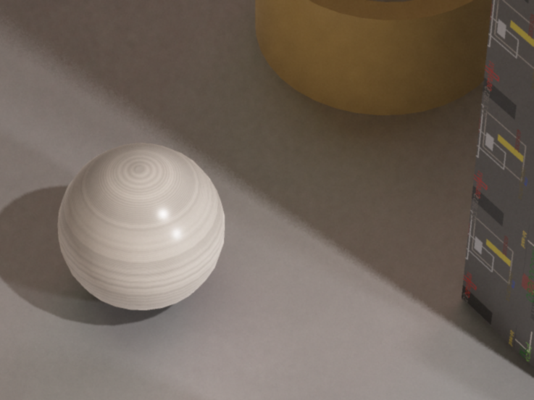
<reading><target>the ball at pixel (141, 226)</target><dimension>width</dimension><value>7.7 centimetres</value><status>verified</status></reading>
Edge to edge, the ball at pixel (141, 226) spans 7.7 centimetres.
